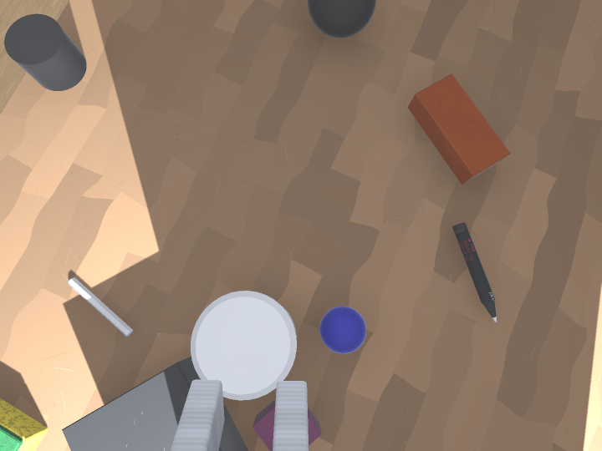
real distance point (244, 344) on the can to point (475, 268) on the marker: 23.1 cm
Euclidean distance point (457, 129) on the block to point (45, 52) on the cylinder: 38.1 cm
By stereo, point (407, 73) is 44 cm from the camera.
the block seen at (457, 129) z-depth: 39.6 cm
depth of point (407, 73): 44 cm
